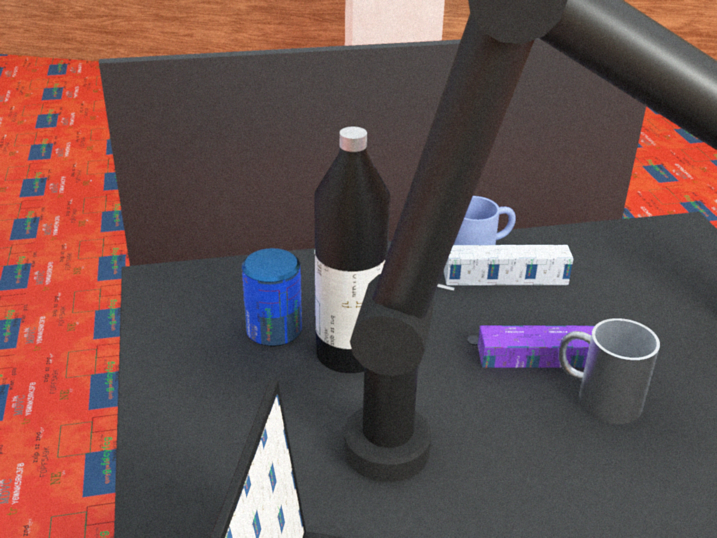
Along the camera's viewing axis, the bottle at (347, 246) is 998 millimetres out.
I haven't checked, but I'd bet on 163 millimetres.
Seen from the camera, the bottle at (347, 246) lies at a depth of 998 millimetres.
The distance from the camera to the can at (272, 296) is 1097 millimetres.
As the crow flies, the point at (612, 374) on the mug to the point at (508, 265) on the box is 291 millimetres.
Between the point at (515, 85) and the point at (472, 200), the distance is 616 millimetres.
